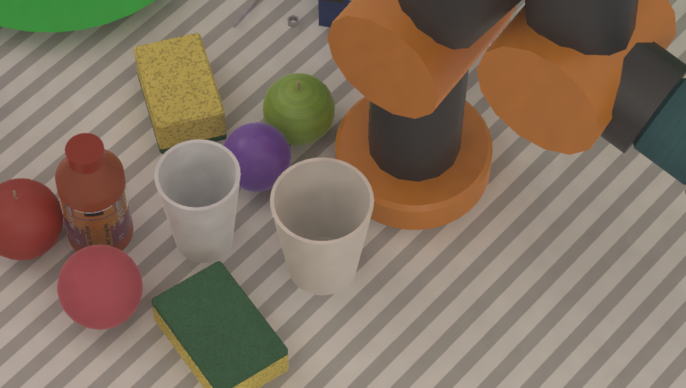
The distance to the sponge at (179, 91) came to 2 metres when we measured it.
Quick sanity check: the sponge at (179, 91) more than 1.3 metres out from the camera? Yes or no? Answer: Yes
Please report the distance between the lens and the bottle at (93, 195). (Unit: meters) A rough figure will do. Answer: 1.8 metres
